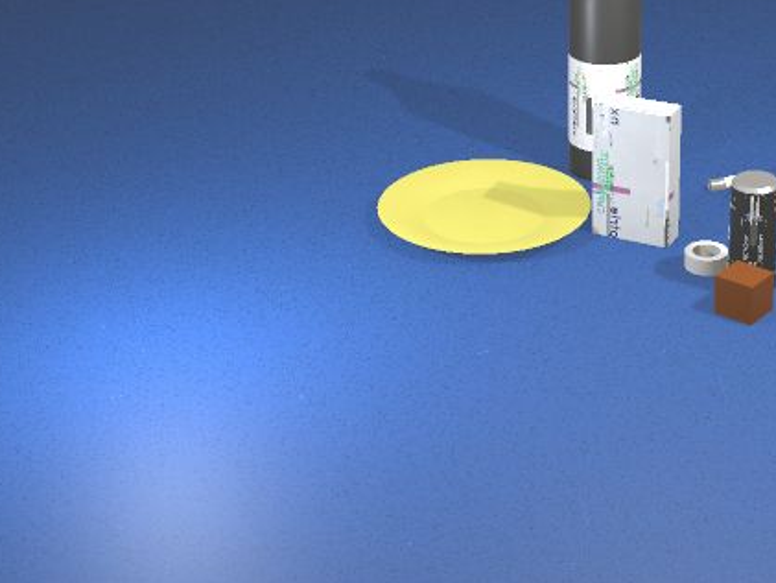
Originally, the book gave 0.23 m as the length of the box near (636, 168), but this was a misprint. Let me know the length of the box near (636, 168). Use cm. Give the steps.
Depth: about 236.9 cm
Edge pixels: (634, 240), (638, 98)
Span in pixels = sqrt((638 - 634)^2 + (240 - 98)^2) = 142 px
Focal length: about 2080 px
Actual span = depth * span in pixels / focal length = 236.9 * 142 / 2080 = 16.2 cm
